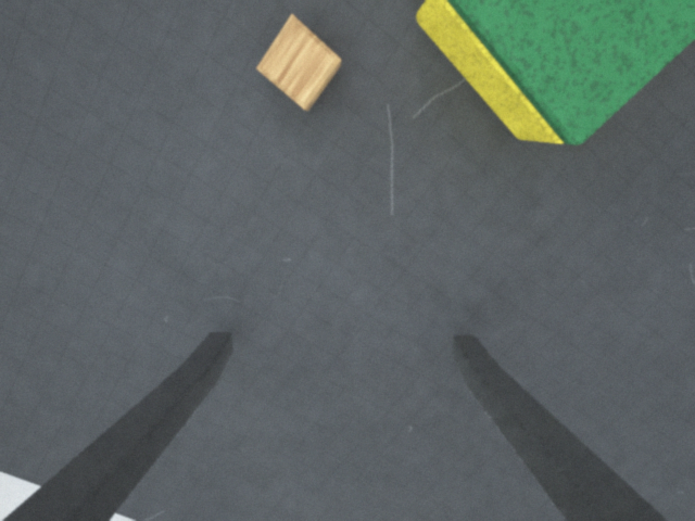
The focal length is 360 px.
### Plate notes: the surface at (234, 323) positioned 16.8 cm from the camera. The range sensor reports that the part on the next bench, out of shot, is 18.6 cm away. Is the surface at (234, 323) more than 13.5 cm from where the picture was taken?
yes

